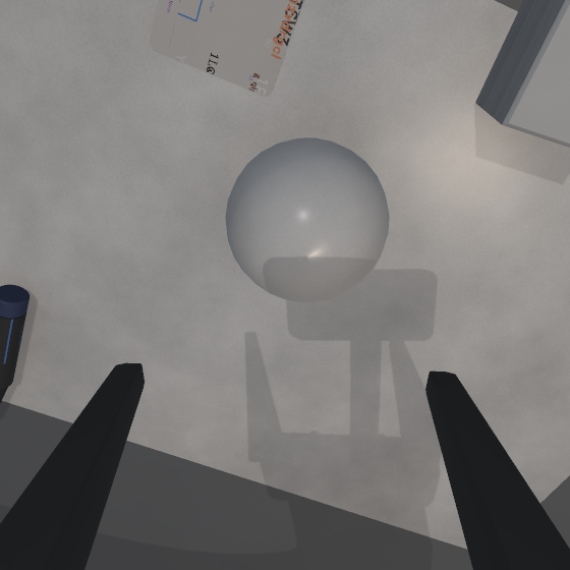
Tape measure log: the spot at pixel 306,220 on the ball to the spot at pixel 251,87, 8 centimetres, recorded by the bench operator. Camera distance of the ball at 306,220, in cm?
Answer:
Around 19 centimetres
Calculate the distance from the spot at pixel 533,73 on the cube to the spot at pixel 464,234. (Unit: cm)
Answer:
Around 9 centimetres
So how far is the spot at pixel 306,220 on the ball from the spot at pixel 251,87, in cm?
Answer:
8 centimetres
